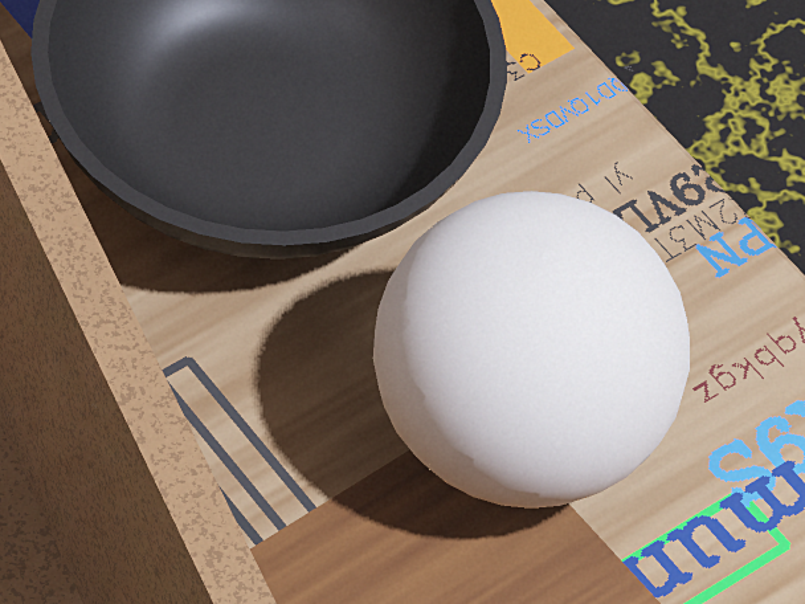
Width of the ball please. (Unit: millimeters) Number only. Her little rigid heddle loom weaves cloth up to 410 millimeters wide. 52
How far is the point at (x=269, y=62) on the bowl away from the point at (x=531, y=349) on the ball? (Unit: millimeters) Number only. 109
